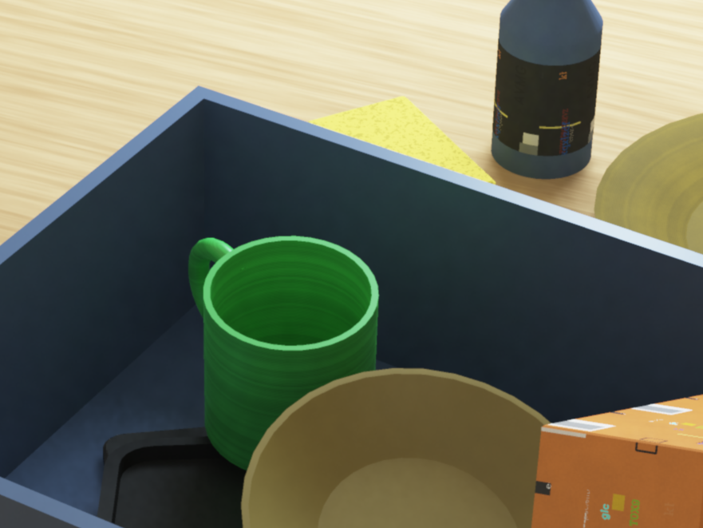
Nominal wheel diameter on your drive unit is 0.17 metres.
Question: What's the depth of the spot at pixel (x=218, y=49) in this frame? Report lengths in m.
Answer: roughly 1.598 metres

